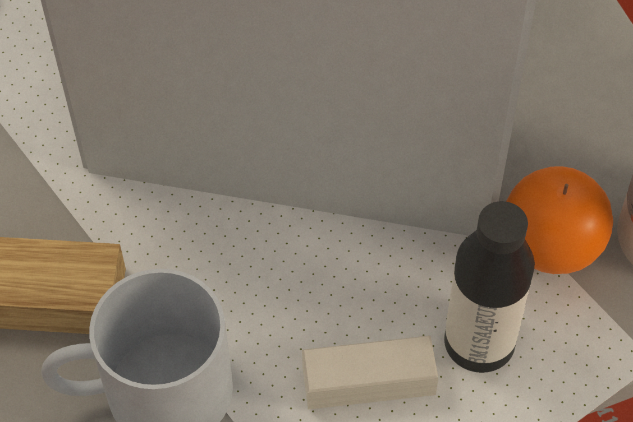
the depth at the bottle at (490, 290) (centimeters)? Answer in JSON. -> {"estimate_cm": 90.5}
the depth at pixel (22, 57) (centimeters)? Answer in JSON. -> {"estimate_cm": 115}
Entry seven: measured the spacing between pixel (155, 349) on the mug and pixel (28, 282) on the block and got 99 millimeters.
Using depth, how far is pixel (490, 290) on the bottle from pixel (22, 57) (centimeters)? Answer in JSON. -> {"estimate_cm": 45.4}
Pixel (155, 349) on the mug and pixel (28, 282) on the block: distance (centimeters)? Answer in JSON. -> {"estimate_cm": 9.9}
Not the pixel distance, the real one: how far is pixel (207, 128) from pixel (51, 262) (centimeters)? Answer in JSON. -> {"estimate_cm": 14.3}
